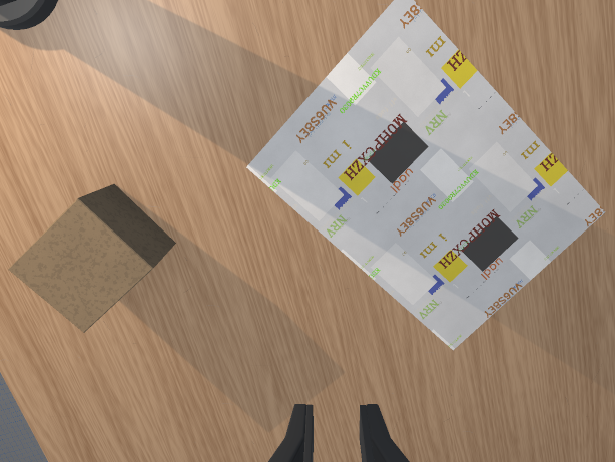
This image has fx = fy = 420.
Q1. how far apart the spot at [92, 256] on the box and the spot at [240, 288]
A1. About 14.5 centimetres.

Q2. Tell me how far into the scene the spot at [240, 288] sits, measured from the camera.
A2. Close to 43.9 centimetres.

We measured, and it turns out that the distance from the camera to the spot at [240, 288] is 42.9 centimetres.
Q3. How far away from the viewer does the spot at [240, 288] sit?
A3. The depth is 42.9 centimetres.

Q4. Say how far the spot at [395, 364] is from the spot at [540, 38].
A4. It comes to 34.4 centimetres.

